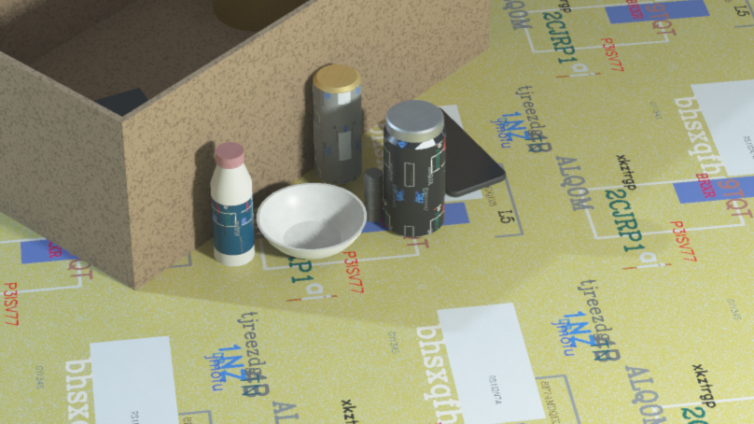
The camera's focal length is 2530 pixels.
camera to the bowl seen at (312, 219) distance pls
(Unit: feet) 9.1 ft.
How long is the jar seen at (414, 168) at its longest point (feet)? It measures roughly 0.5 ft.
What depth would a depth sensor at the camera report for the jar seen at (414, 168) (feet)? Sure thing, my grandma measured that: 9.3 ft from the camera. Based on your figure, 9.3 ft.
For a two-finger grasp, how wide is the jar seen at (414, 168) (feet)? 0.2 ft wide.
